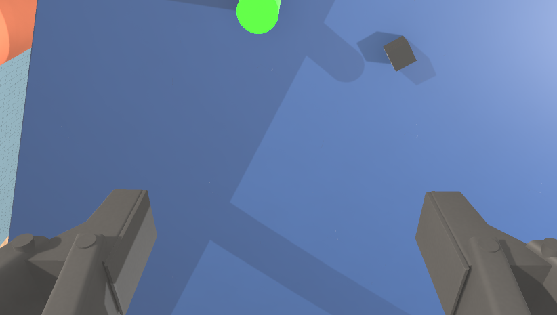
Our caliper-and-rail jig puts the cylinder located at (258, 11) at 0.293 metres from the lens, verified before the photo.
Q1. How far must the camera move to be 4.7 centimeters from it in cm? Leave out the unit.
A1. 24.6

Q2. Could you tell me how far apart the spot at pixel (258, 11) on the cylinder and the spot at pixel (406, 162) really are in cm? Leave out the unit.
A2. 23.7

